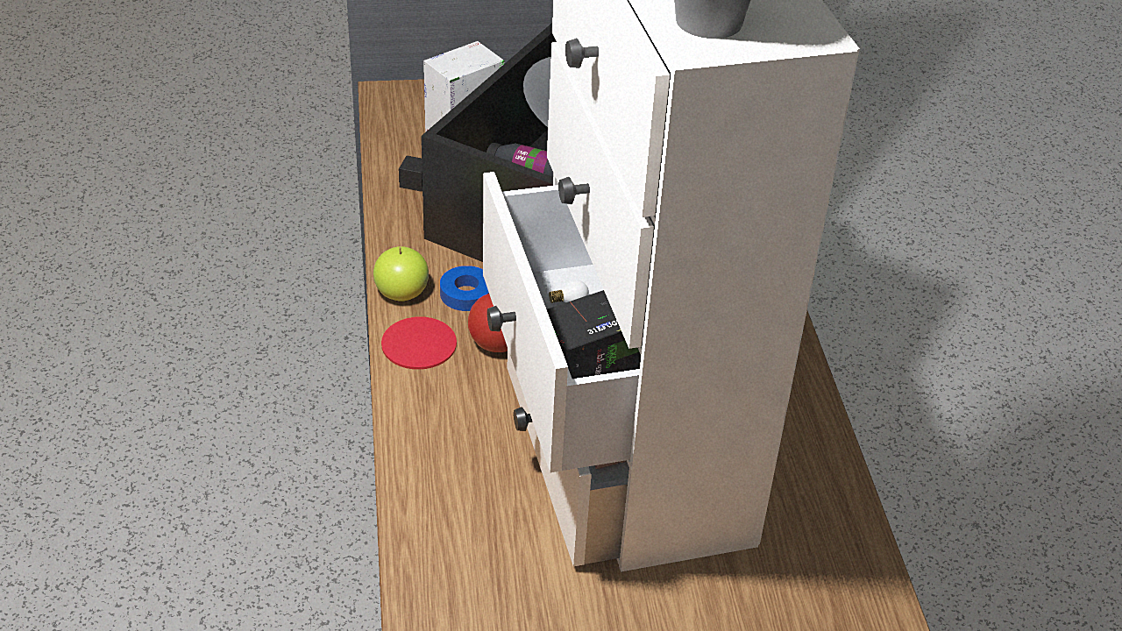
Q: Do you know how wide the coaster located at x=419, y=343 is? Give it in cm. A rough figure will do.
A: 9 cm
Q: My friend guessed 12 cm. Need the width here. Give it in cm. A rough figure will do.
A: 9 cm
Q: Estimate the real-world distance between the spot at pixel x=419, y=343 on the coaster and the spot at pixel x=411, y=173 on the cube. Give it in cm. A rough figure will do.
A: 33 cm
